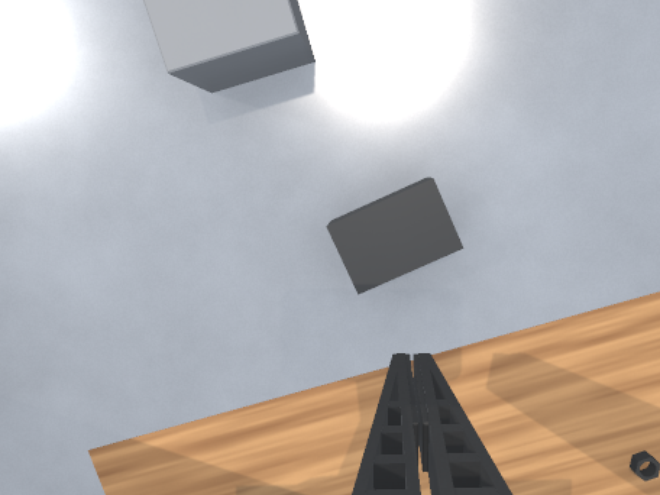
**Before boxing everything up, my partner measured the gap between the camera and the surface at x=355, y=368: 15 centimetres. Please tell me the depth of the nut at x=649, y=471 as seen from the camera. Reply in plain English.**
The nut at x=649, y=471 is at a depth of 14.5 centimetres.

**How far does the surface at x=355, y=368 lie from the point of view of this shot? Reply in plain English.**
The distance between the lens and the surface at x=355, y=368 is 15 centimetres.

